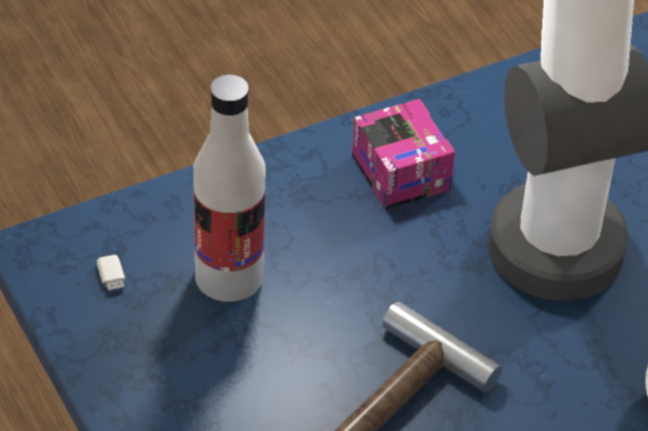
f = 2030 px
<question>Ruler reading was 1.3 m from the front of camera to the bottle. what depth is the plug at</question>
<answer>approximately 1.4 m</answer>
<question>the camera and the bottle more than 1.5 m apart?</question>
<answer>no</answer>
